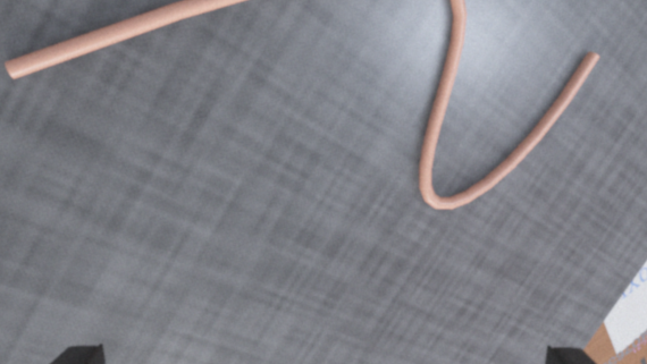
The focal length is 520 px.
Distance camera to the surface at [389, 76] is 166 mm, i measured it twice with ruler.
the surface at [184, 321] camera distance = 172 mm
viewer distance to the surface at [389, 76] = 166 mm
